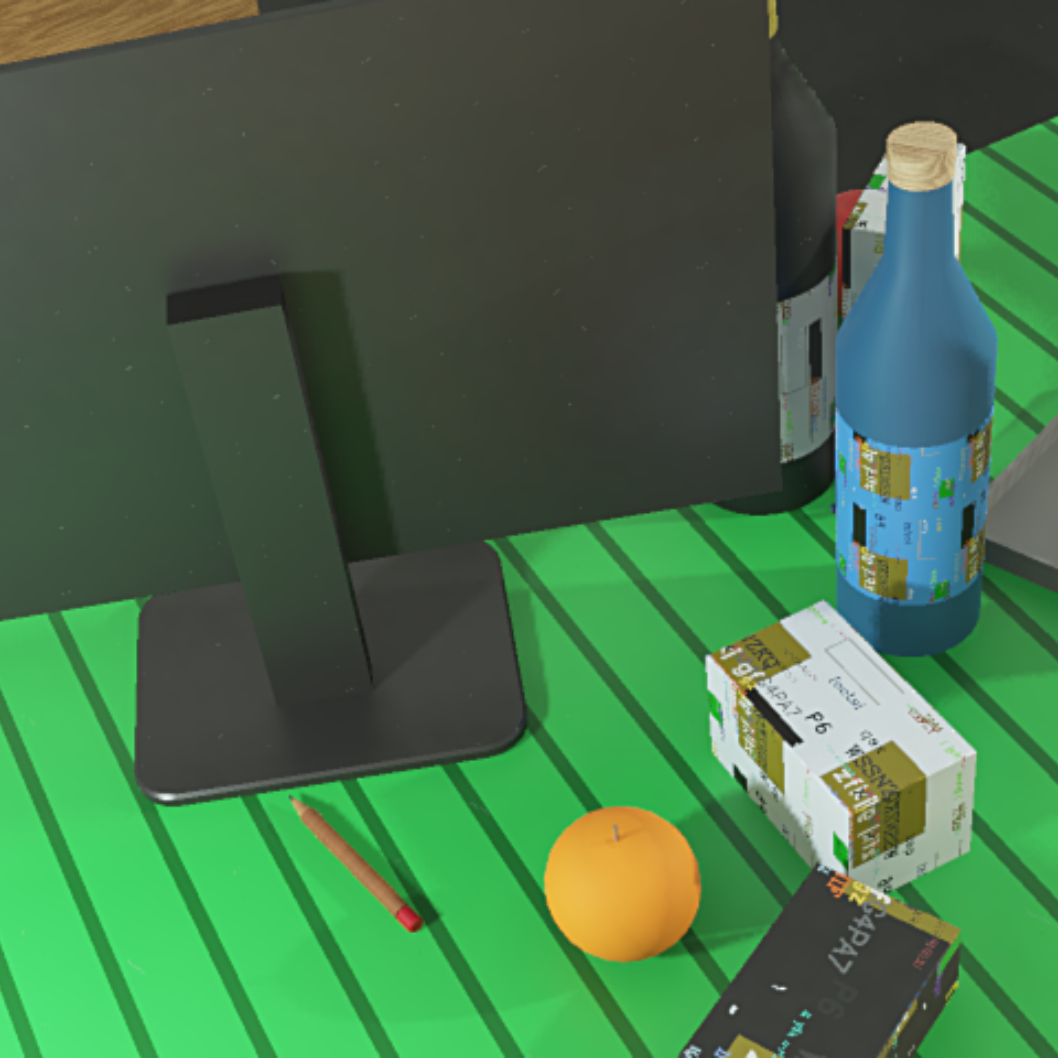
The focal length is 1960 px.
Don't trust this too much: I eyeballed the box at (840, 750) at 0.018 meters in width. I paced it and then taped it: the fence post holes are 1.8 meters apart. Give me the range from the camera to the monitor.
The range from the camera to the monitor is 0.932 meters.

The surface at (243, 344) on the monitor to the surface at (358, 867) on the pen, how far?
As the crow flies, the surface at (243, 344) on the monitor to the surface at (358, 867) on the pen is 0.279 meters.

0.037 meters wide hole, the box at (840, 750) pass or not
no

